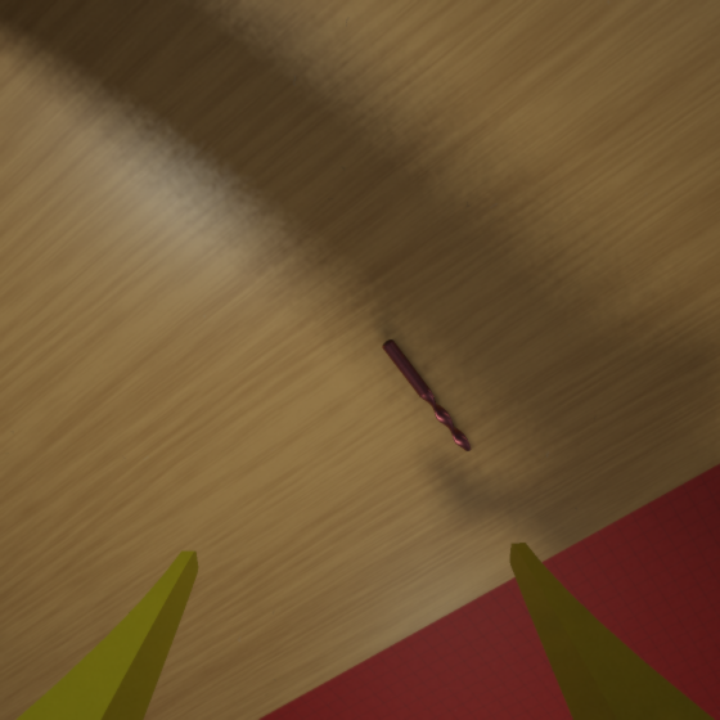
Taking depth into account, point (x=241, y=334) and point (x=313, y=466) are 5 inches apart.
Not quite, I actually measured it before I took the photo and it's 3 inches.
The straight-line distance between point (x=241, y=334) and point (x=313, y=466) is 3 inches.
